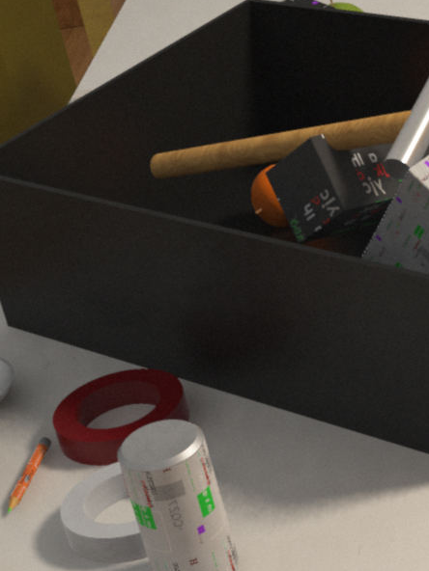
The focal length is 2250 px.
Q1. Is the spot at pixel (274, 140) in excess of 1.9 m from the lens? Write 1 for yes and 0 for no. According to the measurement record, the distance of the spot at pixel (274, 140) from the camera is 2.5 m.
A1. 1

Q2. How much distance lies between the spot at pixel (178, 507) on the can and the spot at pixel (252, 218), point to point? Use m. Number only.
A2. 0.78

